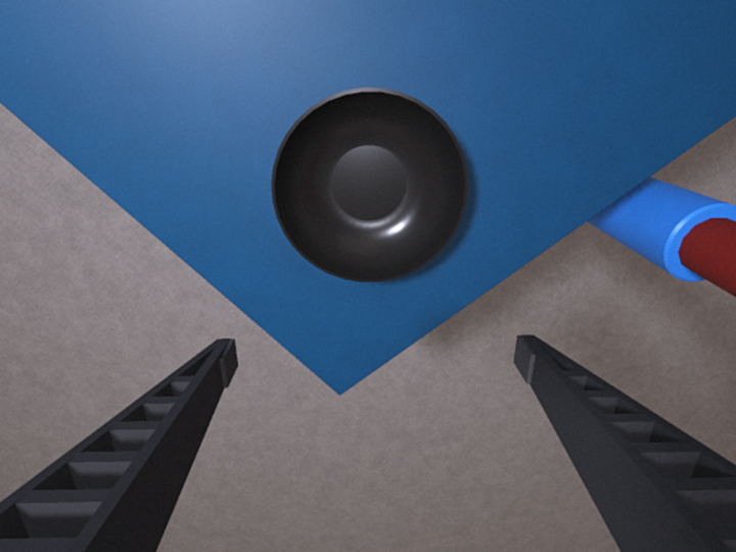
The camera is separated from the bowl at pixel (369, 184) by 42.7 centimetres.
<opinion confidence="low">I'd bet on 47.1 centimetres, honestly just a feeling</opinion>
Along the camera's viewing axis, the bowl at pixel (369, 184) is 42.7 centimetres out.
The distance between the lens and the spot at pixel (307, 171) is 41.1 centimetres.
